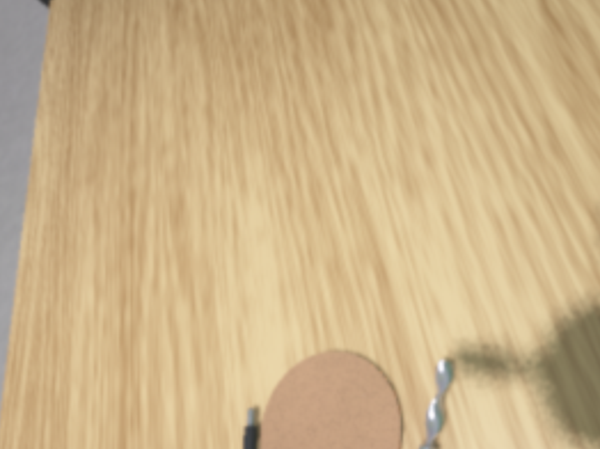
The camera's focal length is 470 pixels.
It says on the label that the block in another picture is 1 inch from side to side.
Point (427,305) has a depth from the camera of 11 inches.
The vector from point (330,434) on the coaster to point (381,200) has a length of 6 inches.
